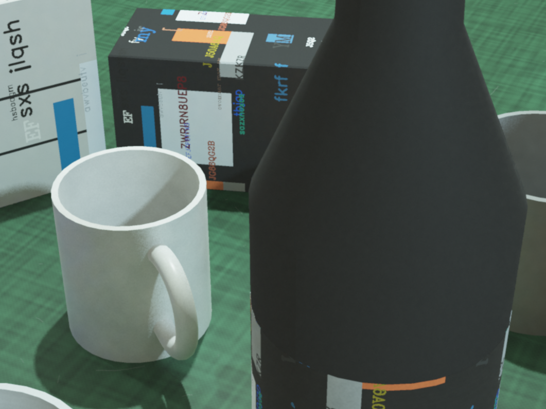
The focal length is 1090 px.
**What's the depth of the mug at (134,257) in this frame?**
19 inches

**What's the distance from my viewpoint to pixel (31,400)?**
15.3 inches

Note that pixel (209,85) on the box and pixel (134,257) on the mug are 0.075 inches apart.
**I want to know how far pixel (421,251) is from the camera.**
10.5 inches

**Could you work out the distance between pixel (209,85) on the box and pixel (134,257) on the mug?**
I think there's been a mix-up: it looks like 6 inches, not 0.075 inches.

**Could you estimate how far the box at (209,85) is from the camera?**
23.7 inches

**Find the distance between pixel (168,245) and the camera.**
19.1 inches

